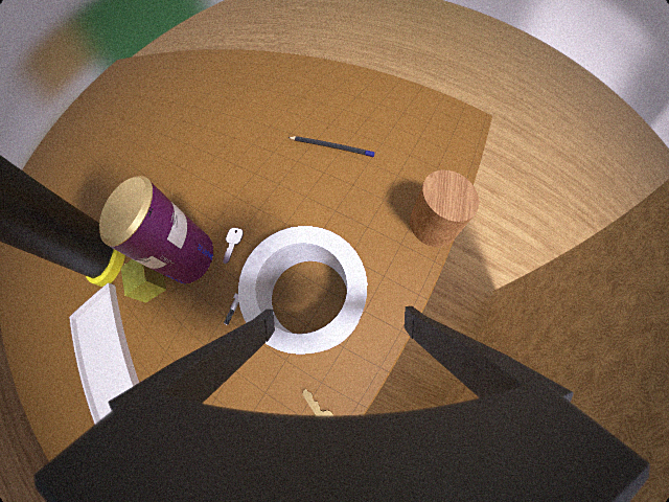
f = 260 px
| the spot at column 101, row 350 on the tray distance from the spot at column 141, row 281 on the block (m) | 0.146 |
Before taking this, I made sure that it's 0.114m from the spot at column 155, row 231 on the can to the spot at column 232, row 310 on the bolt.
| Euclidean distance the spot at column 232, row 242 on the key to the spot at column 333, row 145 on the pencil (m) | 0.178 |
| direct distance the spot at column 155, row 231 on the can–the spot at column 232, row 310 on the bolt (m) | 0.114 |
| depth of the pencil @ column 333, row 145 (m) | 0.323 |
